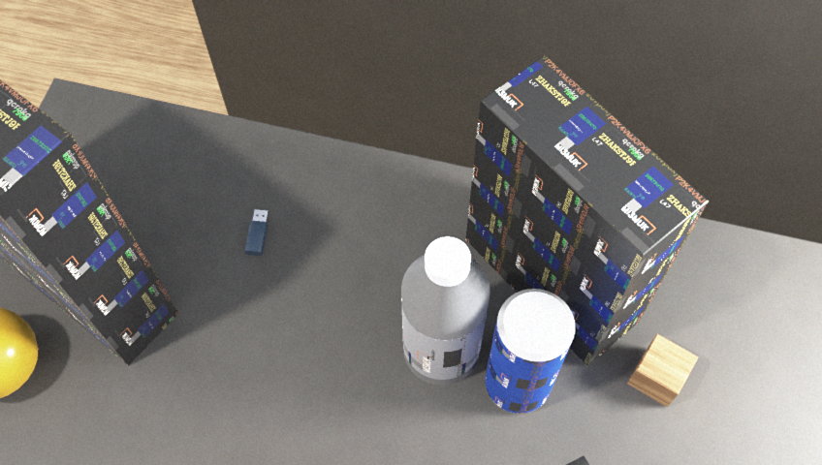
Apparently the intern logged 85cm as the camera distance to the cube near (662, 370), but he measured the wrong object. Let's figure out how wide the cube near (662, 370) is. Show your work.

Distance from the camera ≈ 72.2 cm
Edges: (641, 358), (684, 383)
Span in pixels = √((684 - 641)² + (383 - 358)²) = 50 px
Focal length ≈ 940 px
Real span = distance from the camera × span in pixels / focal length = 72.2 × 50 / 940 = 3.8 cm
